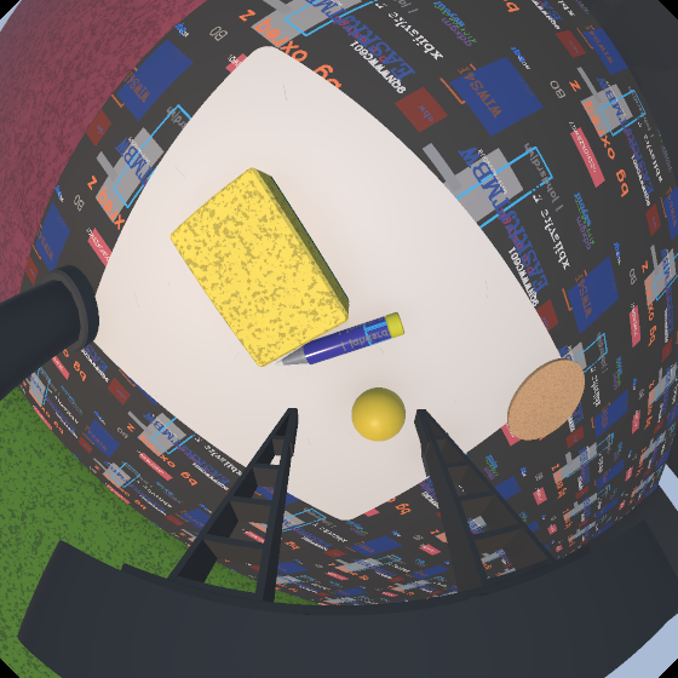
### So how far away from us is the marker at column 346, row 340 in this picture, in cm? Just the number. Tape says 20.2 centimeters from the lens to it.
20.2

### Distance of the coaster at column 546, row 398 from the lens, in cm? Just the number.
23.4

